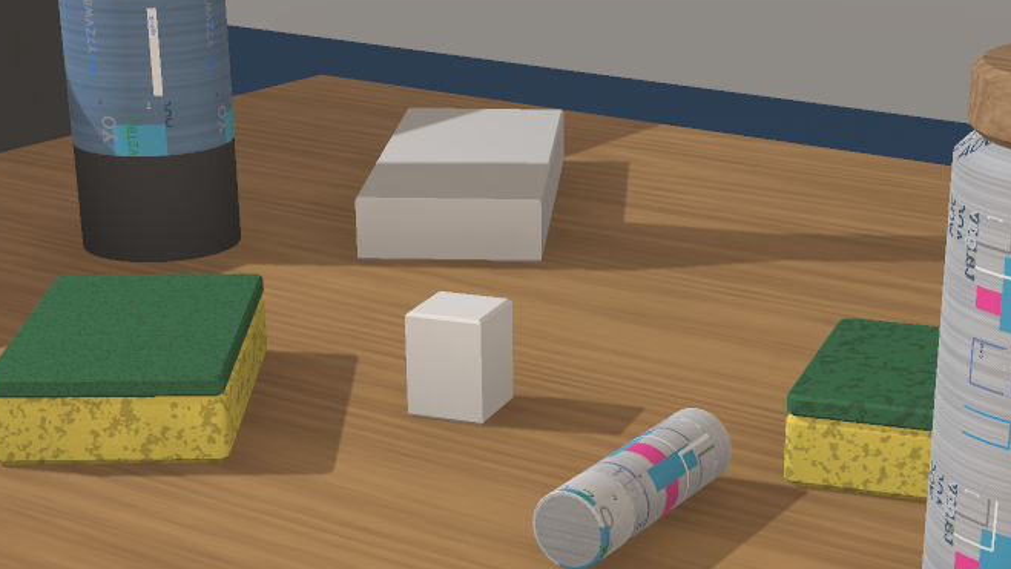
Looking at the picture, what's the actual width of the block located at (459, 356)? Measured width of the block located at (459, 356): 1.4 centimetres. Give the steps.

Actual size ~ 1.4 cm (as stated)
Answer: 1.4 cm
